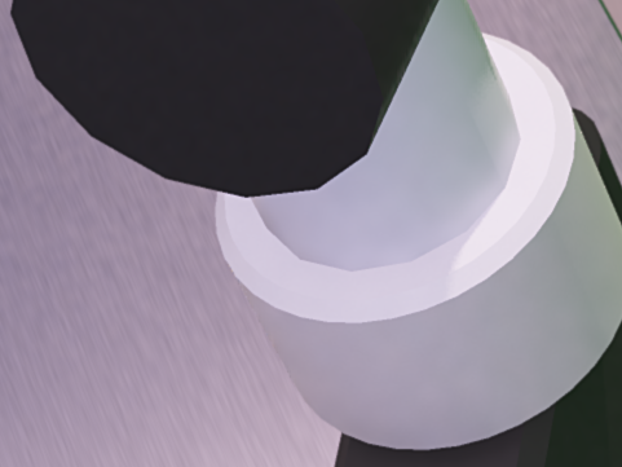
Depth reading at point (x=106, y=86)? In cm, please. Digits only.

71.3

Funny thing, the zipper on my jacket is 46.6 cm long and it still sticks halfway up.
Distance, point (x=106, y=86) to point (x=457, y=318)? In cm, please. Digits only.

8.6

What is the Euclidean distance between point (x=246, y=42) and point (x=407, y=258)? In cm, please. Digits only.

7.8

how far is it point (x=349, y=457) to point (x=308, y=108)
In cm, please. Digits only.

11.4

